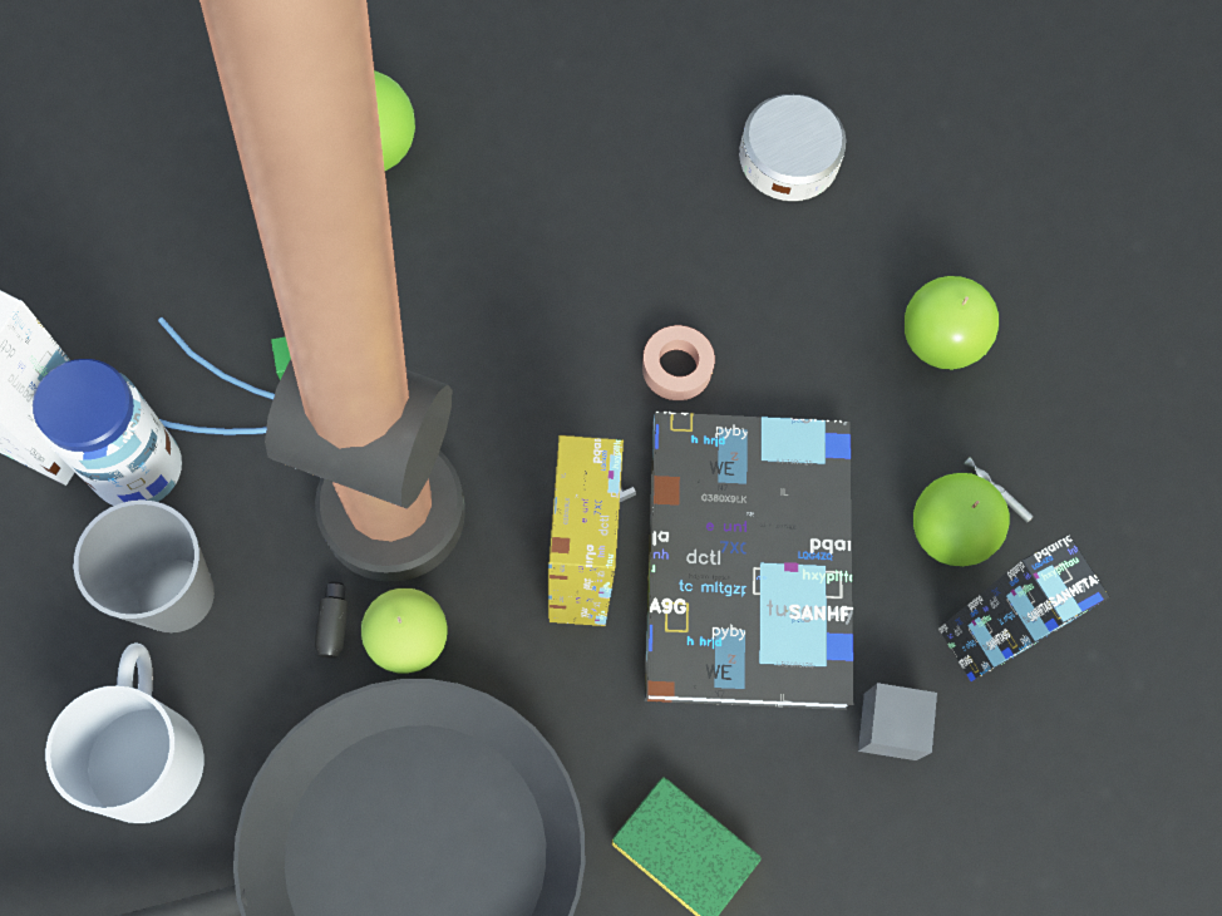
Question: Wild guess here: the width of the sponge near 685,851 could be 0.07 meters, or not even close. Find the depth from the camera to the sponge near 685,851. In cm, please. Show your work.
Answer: Actual size ≈ 5.9 cm
Edge pixels: (659, 883), (713, 818)
Apparent size = √((713 - 659)² + (883 - 818)²) = 85 px
Focal length ≈ 1380 px
Distance from the camera = focal length · actual size / apparent size = 1380 · 5.9 / 85 = 95.8 cm
